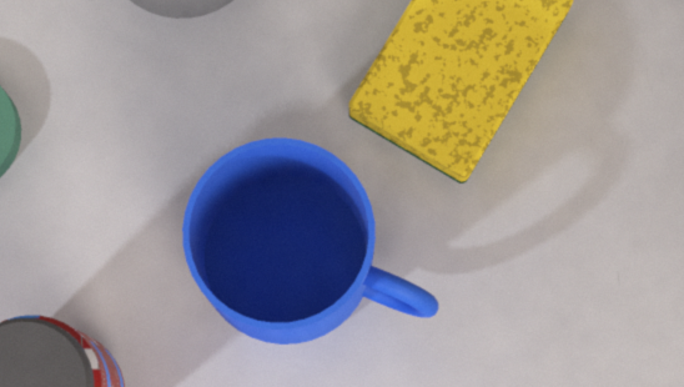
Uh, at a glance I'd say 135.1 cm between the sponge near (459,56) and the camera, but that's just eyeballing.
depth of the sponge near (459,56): 99.9 cm.
